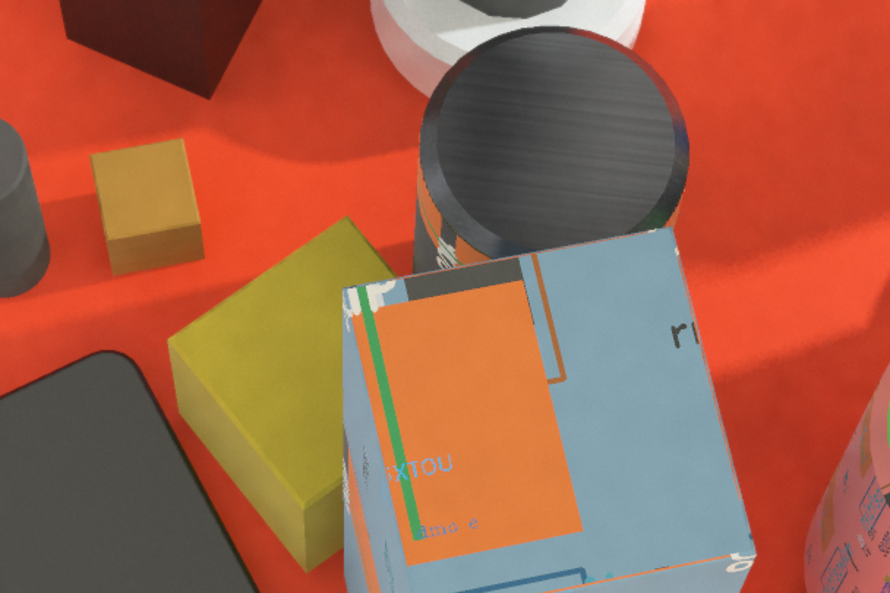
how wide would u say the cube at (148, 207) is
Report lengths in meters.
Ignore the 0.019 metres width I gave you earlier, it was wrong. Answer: 0.026 metres
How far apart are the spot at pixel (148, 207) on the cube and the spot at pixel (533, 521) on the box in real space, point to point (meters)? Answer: 0.253 metres
